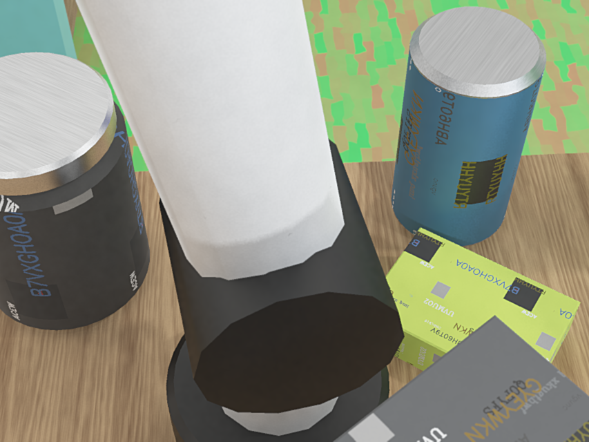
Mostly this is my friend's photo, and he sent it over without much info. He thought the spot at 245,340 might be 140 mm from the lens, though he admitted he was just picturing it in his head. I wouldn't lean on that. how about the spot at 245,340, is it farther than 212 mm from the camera Yes
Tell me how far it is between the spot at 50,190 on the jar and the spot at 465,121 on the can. The direct distance between the spot at 50,190 on the jar and the spot at 465,121 on the can works out to 196 mm.
